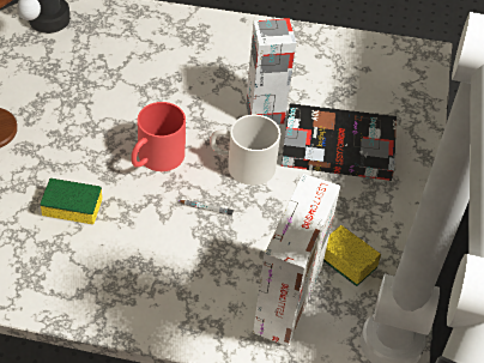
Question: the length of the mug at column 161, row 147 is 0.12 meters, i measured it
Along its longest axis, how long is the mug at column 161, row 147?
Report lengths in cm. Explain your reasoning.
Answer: Real size ≈ 12.0 cm (given)
So the length is 12.0 cm.
